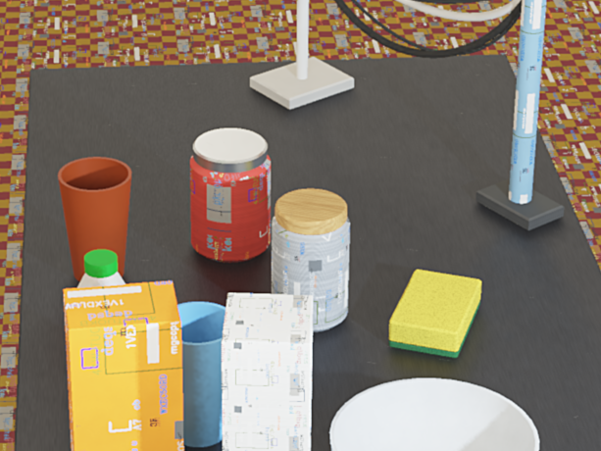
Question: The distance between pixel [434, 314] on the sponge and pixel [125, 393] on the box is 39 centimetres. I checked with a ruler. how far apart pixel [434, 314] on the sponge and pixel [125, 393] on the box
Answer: The distance from pixel [434, 314] on the sponge to pixel [125, 393] on the box is 39 centimetres.

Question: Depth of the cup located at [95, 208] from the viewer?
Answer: The camera sees the cup located at [95, 208] at a depth of 201 centimetres.

